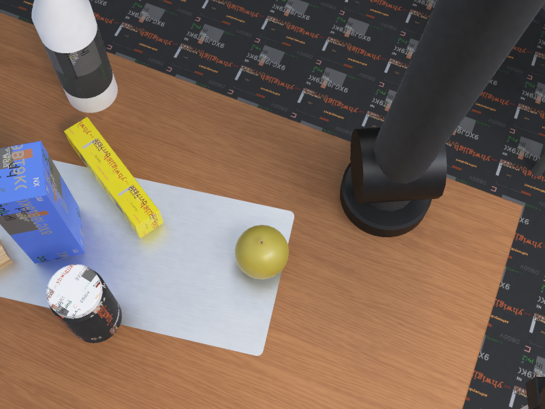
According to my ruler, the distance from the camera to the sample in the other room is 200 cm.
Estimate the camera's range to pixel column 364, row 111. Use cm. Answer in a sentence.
Its depth is about 191.8 cm.
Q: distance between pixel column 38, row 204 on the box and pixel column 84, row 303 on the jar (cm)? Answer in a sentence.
It's about 12.5 cm.
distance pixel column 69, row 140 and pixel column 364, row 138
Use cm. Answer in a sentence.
It's about 42.3 cm.
